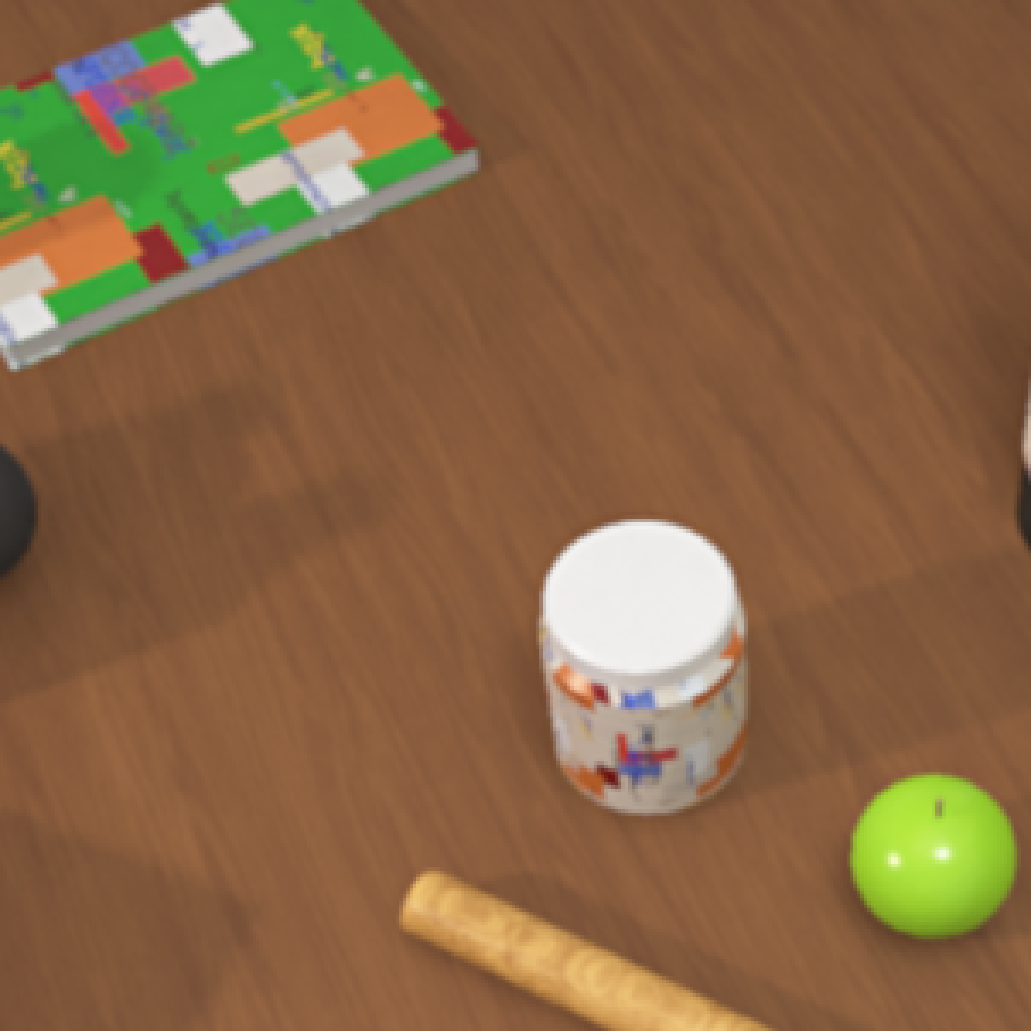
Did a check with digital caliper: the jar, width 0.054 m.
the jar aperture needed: 0.054 m
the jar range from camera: 0.606 m
